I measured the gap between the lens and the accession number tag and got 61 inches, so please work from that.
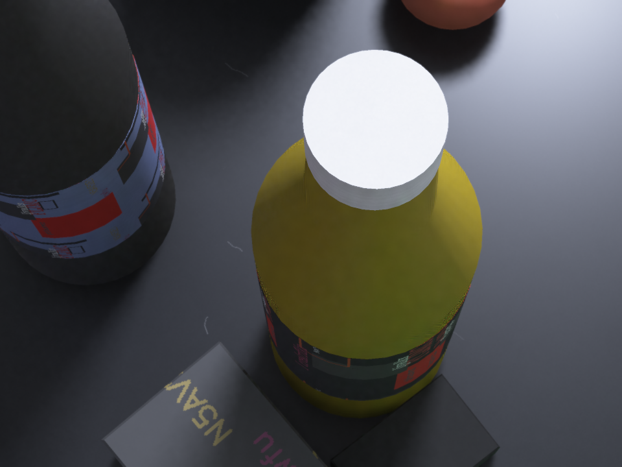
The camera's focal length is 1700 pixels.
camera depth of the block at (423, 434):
21 inches
